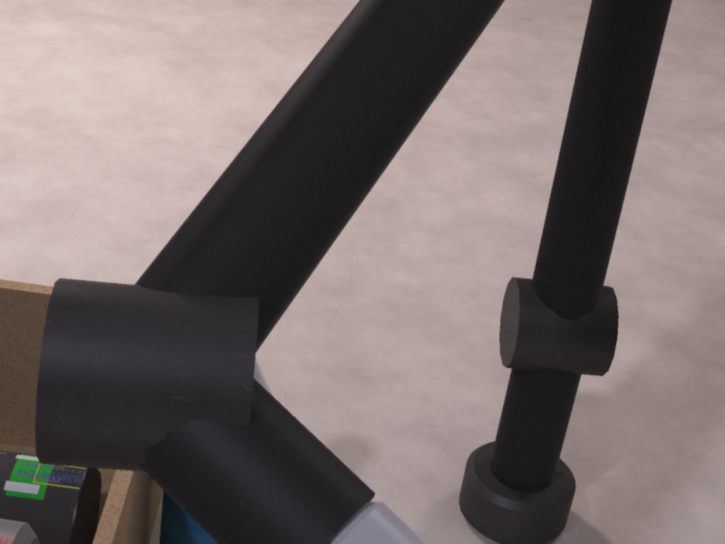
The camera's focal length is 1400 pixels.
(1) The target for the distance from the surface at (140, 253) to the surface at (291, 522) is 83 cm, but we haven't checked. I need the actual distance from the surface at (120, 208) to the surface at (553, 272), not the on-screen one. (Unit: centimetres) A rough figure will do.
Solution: 48 cm.
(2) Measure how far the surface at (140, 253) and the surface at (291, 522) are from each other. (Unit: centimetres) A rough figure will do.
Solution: 75 cm.
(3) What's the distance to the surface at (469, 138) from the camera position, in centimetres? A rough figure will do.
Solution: 136 cm.
